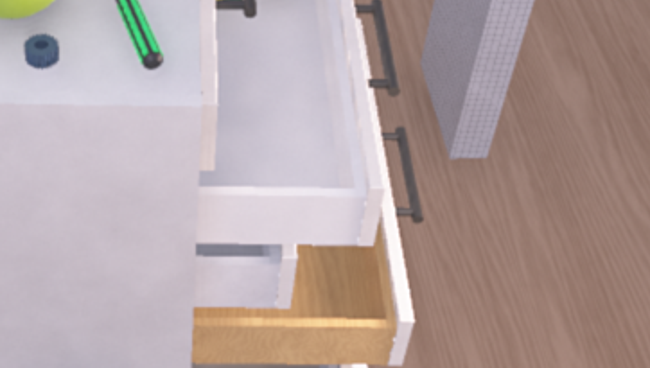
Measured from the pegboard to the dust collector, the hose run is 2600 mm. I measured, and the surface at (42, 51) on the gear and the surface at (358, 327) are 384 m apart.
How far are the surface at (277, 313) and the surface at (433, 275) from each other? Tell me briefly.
About 1362 mm.
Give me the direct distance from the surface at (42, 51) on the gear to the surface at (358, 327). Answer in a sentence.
I think there's been a mix-up: it looks like 384 mm, not 384 m.
